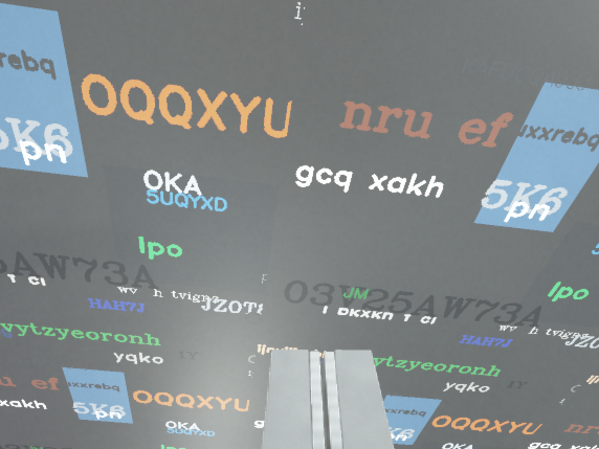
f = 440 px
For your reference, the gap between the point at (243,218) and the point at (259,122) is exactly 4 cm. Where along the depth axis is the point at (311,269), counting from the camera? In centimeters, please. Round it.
19
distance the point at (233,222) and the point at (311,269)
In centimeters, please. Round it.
4
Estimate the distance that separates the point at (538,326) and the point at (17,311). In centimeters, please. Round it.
25
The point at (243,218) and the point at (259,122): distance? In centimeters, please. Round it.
4
